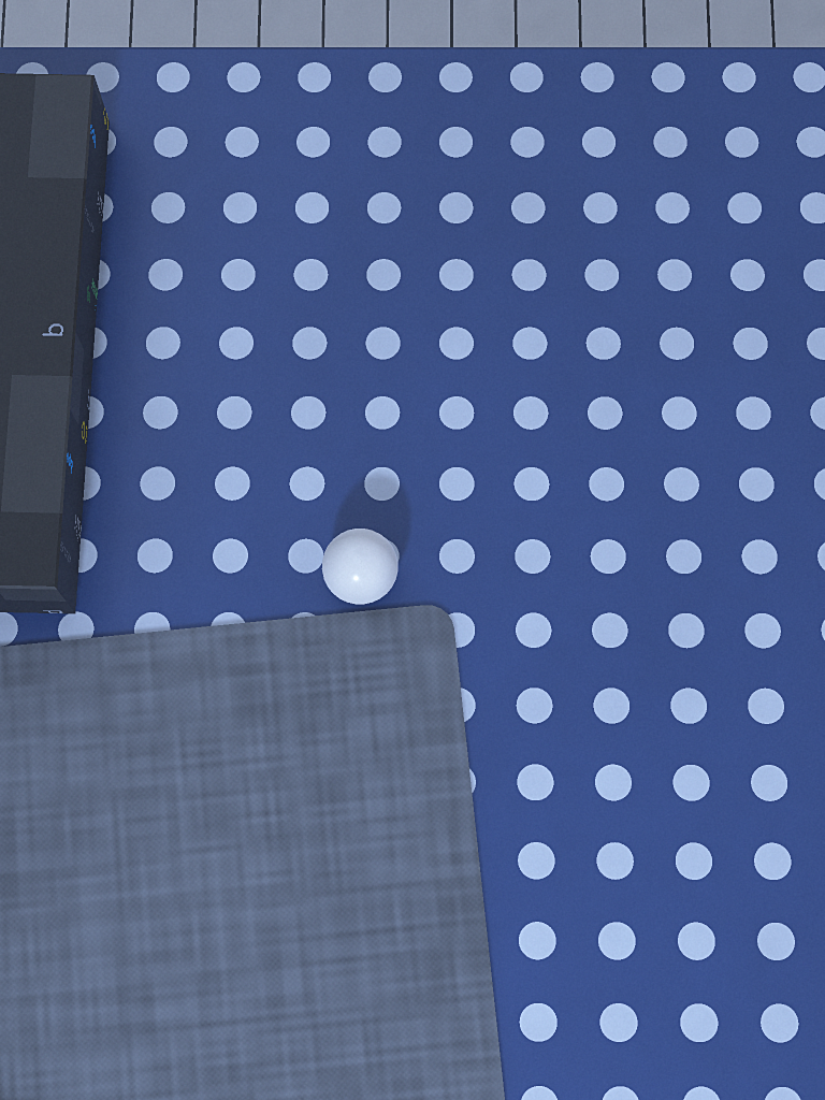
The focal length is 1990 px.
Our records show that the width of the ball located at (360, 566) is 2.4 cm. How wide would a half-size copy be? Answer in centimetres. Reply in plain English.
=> That comes to 1.2 cm.
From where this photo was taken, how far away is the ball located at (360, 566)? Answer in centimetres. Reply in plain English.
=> The ball located at (360, 566) has a depth from the camera of 64 cm.
